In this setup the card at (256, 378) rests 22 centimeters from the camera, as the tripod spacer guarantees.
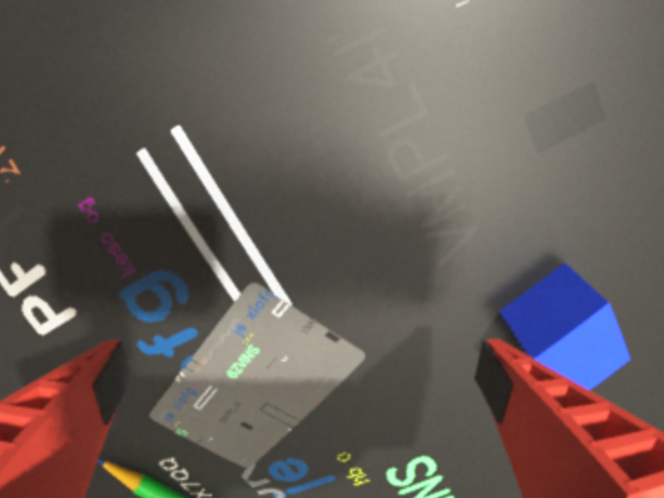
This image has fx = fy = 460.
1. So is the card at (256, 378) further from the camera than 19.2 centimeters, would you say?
Yep
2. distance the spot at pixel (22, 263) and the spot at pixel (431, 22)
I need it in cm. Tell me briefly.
It comes to 21.7 centimeters.
